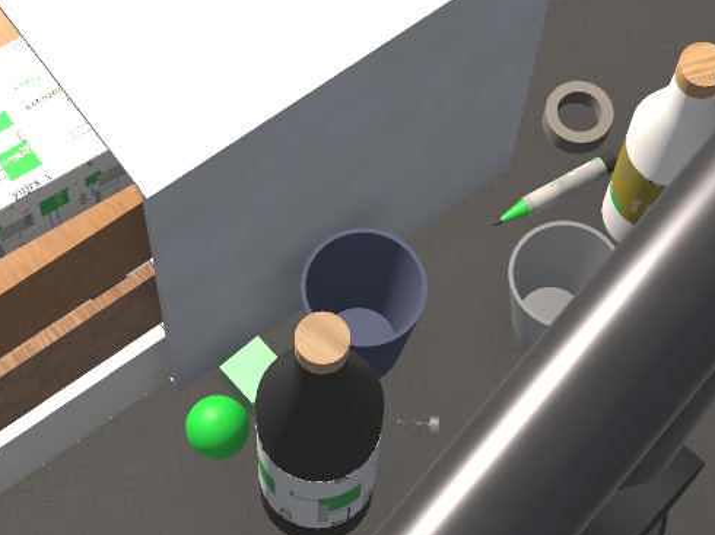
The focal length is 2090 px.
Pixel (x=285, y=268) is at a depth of 1.353 m.
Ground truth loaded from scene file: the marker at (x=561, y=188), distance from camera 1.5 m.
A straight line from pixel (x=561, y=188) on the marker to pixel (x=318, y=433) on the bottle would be 0.363 m long.
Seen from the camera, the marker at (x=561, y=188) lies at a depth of 1.5 m.
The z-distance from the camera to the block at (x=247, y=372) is 1.421 m.
